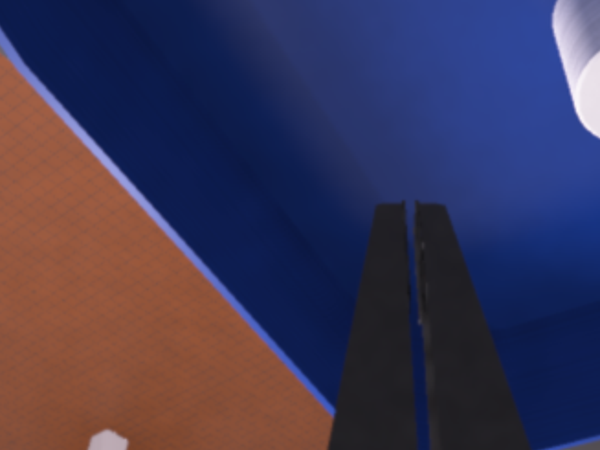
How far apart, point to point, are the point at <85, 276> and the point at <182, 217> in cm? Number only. 120.1
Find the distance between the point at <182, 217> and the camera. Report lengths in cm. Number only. 29.5
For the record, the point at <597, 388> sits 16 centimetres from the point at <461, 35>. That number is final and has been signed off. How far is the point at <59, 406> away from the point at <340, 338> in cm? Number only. 140.9
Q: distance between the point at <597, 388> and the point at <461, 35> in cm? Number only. 16
